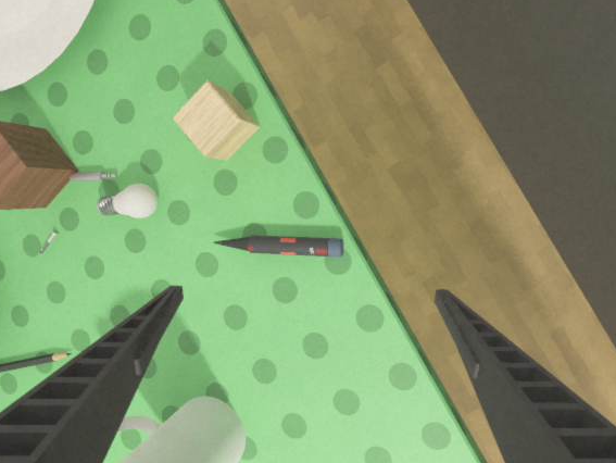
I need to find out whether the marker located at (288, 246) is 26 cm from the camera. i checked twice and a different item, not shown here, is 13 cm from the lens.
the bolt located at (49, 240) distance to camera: 39 cm.
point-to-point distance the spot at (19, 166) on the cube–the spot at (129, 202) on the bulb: 9 cm.
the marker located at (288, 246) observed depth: 32 cm.
